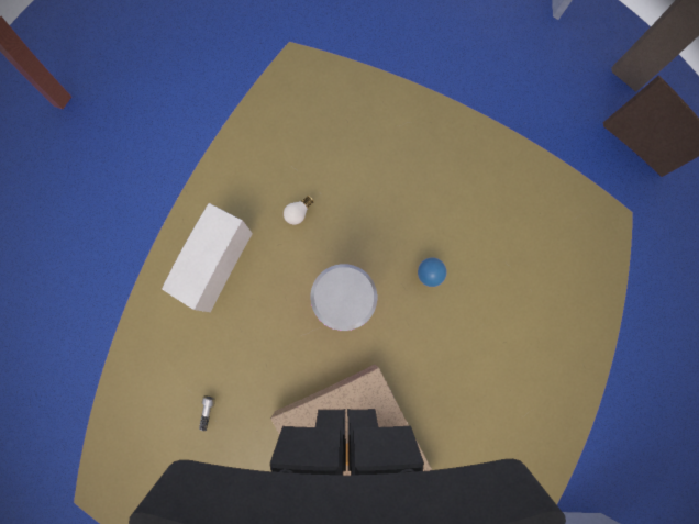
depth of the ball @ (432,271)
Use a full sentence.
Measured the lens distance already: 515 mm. Measured from the camera, the ball @ (432,271) is 515 mm away.
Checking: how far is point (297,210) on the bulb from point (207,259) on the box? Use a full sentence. The segment joining point (297,210) on the bulb and point (207,259) on the box has a length of 169 mm.
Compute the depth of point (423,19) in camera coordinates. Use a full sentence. Relative to the camera, point (423,19) sits at a depth of 1772 mm.
